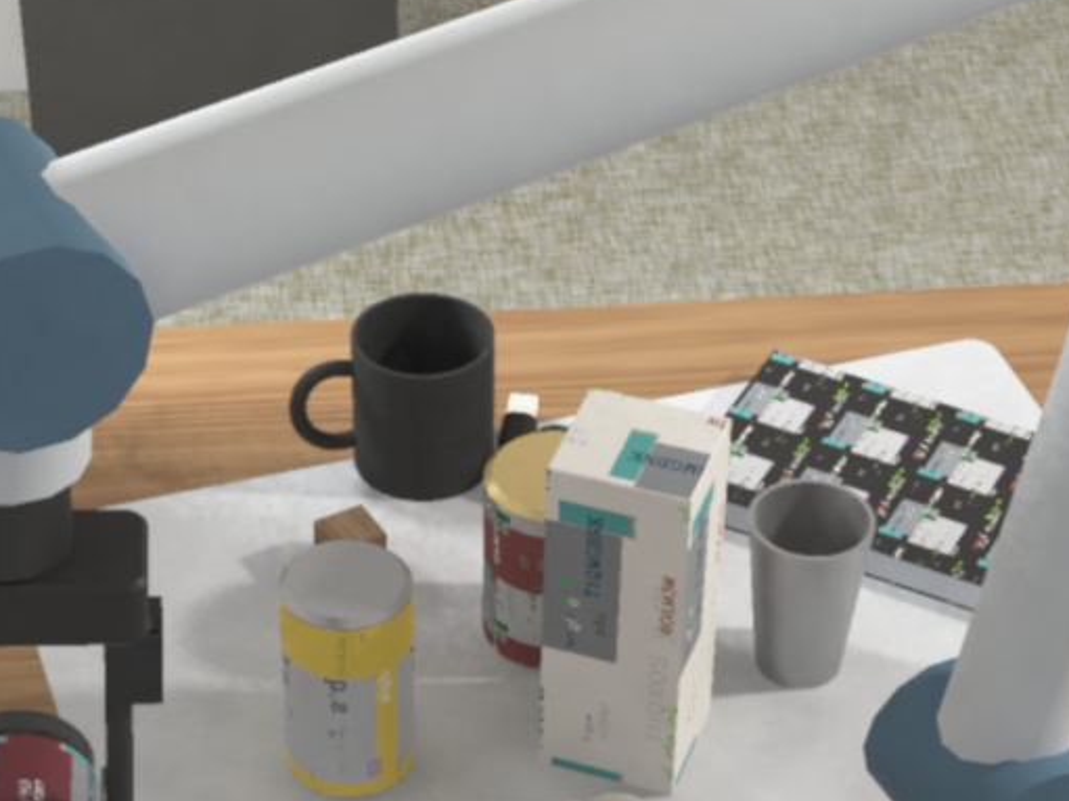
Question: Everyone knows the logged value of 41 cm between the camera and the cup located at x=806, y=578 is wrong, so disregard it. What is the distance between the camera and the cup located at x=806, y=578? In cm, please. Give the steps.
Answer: True size ≈ 11.0 cm
Endpoints: (771, 681), (822, 480)
Size in the image = √((822 − 771)² + (681 − 480)²) = 207 px
Focal length ≈ 3130 px
Depth = focal length × true size / size in the image = 3130 × 11.0 / 207 = 166.3 cm
